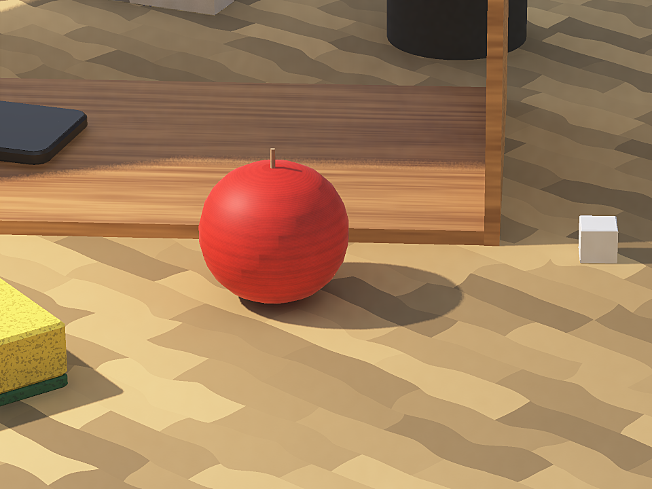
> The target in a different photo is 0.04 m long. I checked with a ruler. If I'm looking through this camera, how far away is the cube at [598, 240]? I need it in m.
It's roughly 1.55 m from the lens.
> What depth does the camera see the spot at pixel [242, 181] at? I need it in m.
The spot at pixel [242, 181] sits about 1.48 m away.
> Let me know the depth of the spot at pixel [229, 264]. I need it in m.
Looks like 1.48 m.
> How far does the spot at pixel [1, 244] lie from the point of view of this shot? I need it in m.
Maybe 1.58 m.
